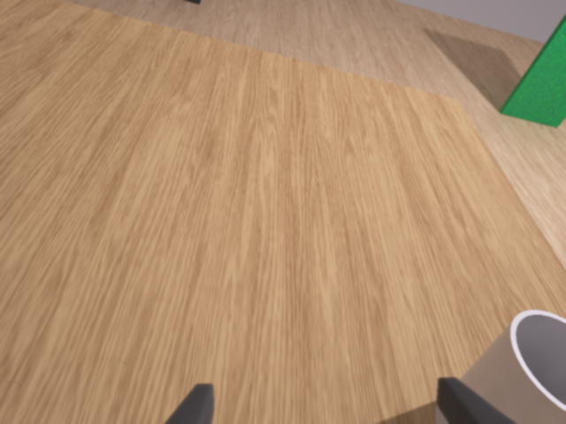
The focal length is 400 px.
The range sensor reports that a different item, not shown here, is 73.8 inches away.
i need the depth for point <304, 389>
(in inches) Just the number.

11.1

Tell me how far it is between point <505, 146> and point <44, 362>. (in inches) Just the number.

100.2

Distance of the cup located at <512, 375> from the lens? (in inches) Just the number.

8.6

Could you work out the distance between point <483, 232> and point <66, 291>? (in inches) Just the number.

16.8

